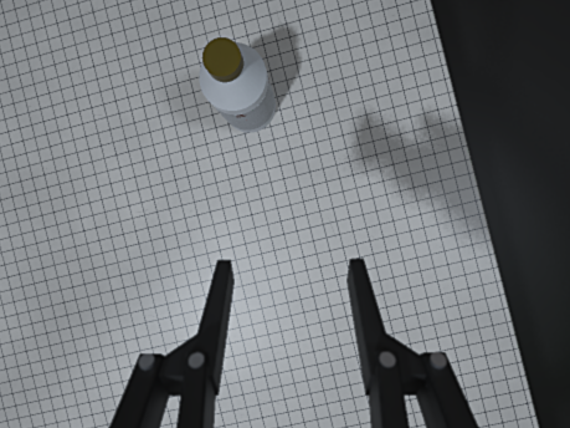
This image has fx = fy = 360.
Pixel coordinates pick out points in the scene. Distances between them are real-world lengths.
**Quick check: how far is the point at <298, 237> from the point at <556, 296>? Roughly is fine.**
94 centimetres.

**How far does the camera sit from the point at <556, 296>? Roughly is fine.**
98 centimetres.

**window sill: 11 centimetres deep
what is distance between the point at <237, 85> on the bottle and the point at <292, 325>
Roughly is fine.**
26 centimetres.

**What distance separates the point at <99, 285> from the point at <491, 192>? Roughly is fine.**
97 centimetres.

